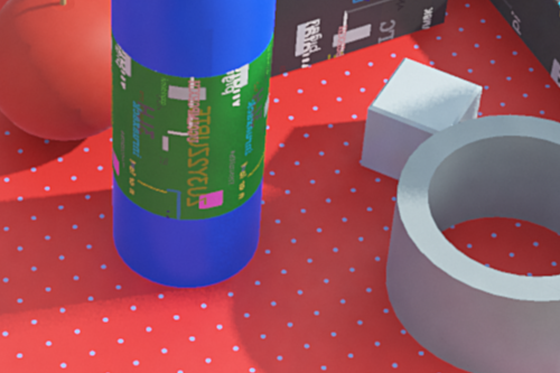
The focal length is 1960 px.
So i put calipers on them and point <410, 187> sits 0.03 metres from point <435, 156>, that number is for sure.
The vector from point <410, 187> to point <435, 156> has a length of 0.03 metres.
